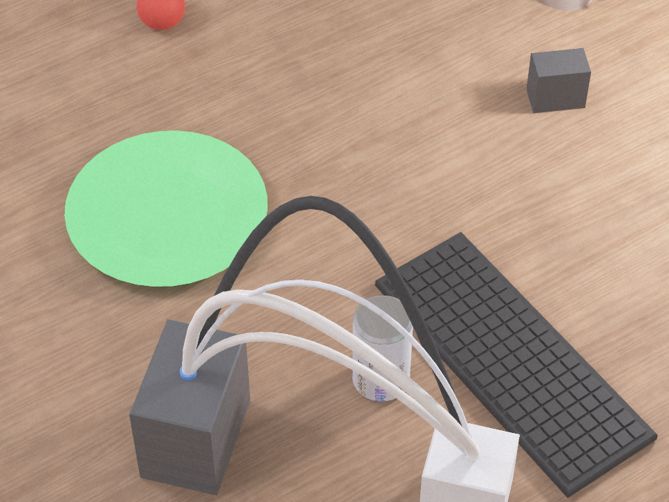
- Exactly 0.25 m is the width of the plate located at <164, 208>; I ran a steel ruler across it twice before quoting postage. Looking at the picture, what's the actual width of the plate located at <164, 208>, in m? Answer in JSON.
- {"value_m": 0.25}
